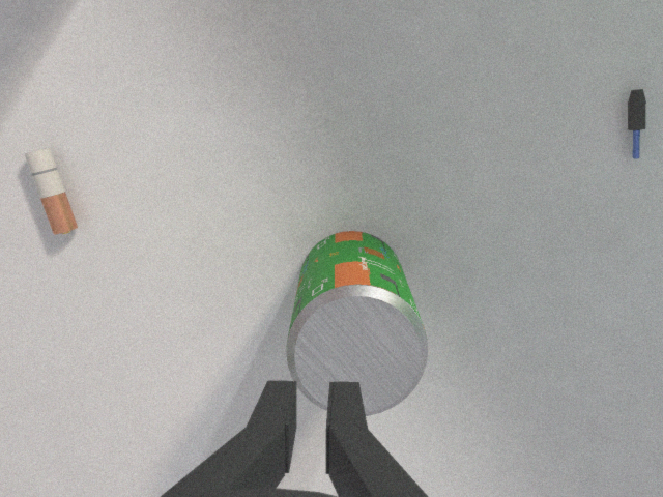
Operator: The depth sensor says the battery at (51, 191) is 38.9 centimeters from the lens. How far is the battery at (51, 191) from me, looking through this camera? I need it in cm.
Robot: 38.9 centimeters
